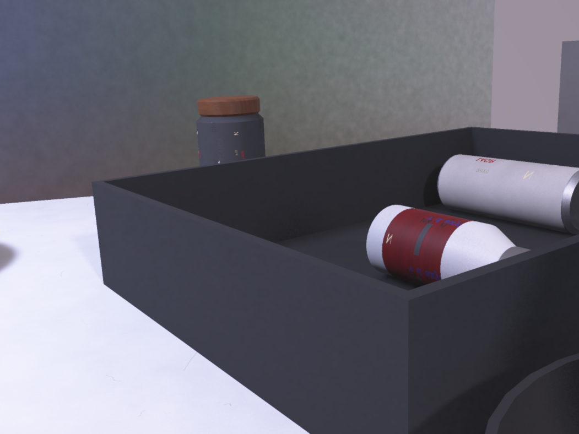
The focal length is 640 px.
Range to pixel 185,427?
Around 27 cm.
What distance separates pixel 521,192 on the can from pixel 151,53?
About 286 cm, straight-line.
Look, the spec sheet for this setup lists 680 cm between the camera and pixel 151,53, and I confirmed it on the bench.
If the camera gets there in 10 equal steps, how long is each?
Going by the figure you gave, it's 68 cm.
